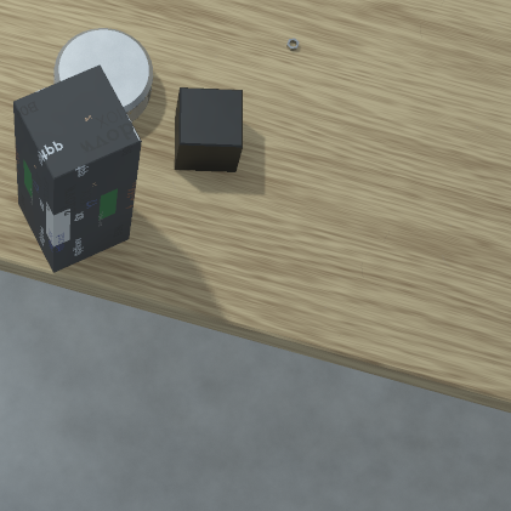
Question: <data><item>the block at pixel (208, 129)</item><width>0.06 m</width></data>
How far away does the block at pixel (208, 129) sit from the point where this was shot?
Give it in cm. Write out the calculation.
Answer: Real size = 6.0 cm (as stated)
Edge pixels: (175, 129), (242, 129)
Apparent size = 242 − 175 = 67 px
Focal length ≈ 1540 px
Depth = focal length × real size / apparent size = 1540 × 6.0 / 67 = 137.9 cm
